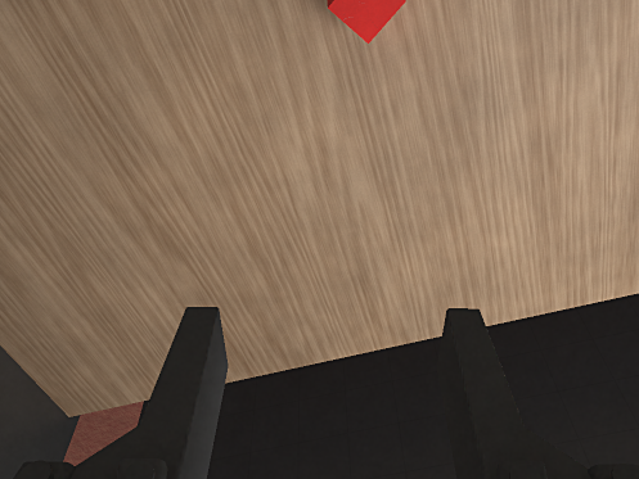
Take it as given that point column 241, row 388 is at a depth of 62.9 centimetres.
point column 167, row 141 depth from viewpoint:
33.8 centimetres
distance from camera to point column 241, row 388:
62.9 centimetres
